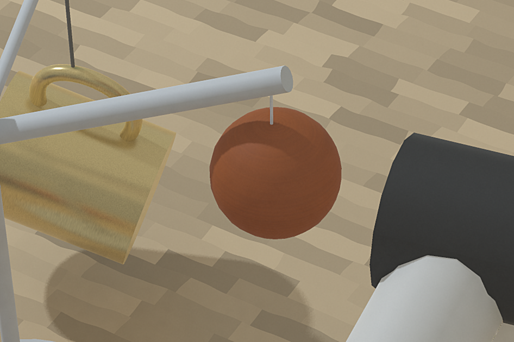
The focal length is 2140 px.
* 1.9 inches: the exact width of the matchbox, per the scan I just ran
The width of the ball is 2.6 inches.
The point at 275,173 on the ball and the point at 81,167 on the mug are 9.3 inches apart.
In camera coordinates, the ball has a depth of 41.3 inches.
